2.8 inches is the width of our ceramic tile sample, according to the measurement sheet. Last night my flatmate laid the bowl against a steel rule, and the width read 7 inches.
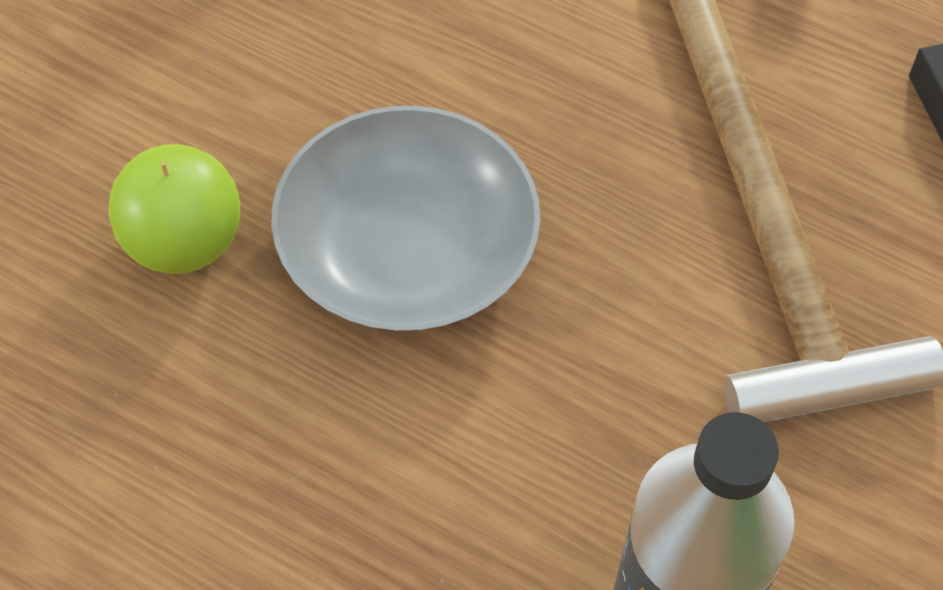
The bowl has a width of 7 inches.
